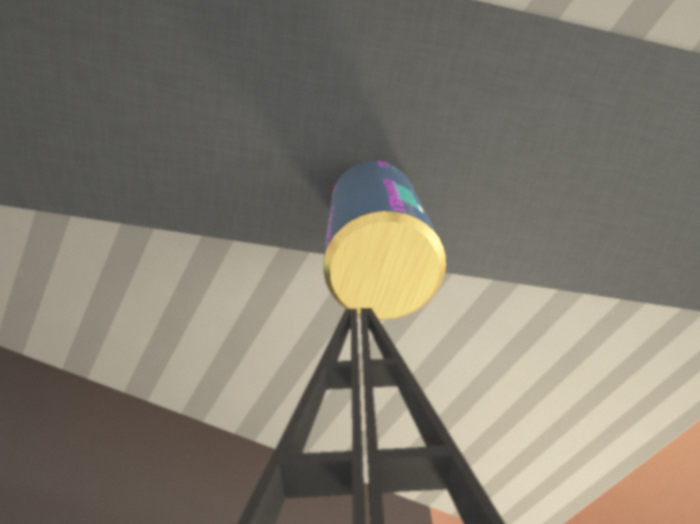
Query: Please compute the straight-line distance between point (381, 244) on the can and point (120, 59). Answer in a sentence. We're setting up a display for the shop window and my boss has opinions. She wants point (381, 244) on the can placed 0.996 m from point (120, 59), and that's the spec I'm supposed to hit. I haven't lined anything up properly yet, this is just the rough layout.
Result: The segment joining point (381, 244) on the can and point (120, 59) has a length of 0.227 m.
